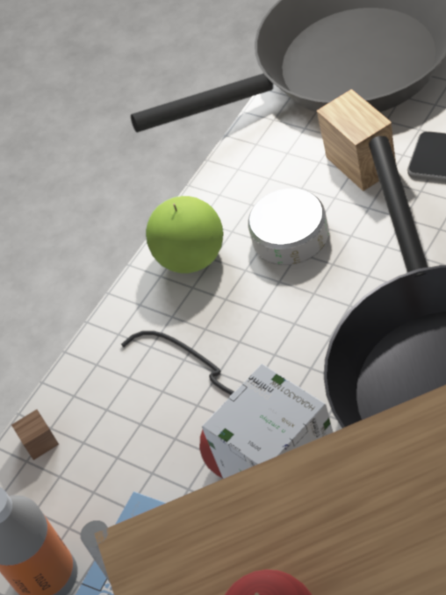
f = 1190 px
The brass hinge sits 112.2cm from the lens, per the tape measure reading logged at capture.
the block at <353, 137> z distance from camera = 126.7cm
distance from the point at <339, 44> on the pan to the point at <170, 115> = 24.9cm
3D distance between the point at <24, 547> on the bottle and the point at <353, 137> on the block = 55.7cm
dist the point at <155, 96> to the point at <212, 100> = 135.3cm
